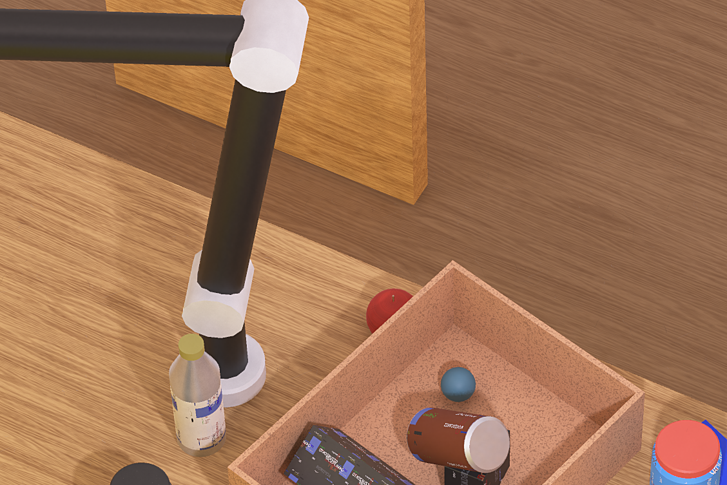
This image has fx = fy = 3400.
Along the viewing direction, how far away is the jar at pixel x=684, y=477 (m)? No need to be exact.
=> 3.9
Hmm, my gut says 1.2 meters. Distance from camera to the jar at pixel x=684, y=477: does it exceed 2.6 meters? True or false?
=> True
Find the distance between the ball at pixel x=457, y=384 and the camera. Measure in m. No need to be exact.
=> 4.1
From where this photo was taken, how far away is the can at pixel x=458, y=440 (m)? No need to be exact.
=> 3.9
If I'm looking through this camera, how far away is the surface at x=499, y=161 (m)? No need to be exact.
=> 5.5
